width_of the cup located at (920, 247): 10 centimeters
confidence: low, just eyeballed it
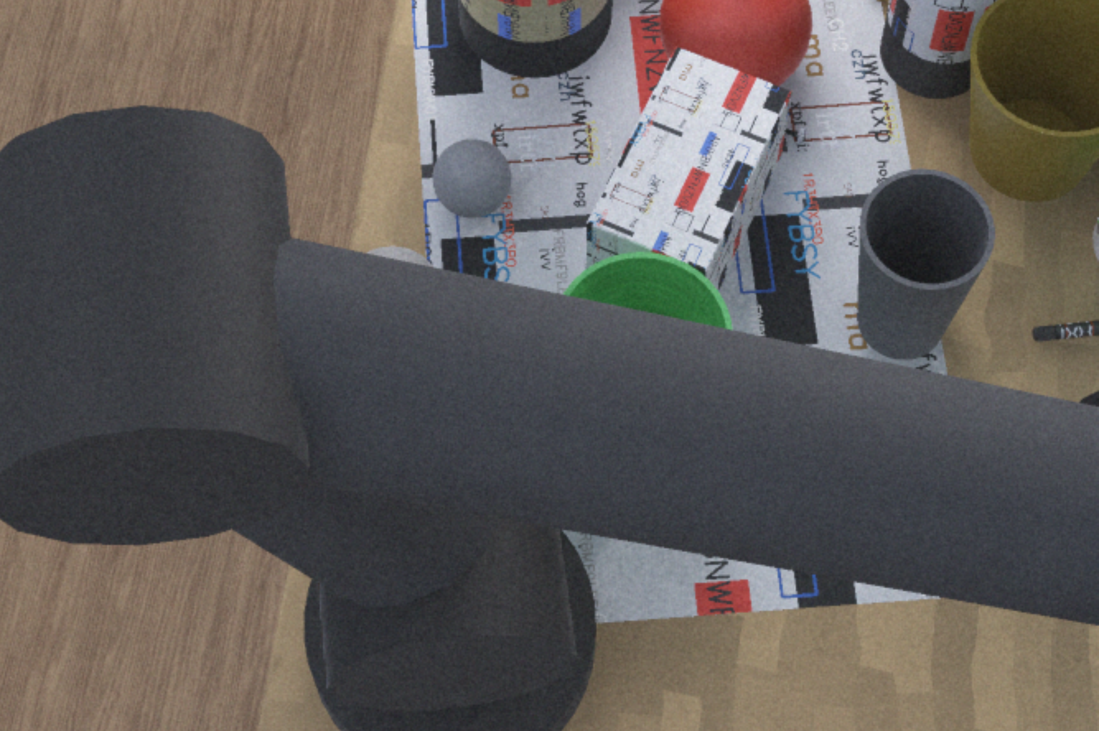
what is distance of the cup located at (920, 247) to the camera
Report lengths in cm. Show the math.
True size ≈ 6.4 cm
Opposite edges: (858, 263), (982, 266)
Apparent size = sqrt((982 - 858)^2 + (266 - 263)^2) = 124 px
Focal length ≈ 2370 px
Distance = focal length * true size / apparent size = 2370 * 6.4 / 124 = 122.3 cm
